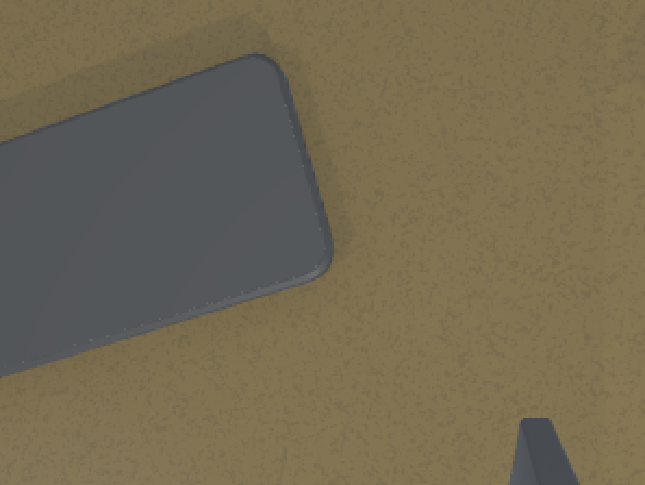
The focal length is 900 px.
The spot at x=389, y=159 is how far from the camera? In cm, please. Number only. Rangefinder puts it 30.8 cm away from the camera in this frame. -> 30.8
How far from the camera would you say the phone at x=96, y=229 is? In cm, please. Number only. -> 31.6
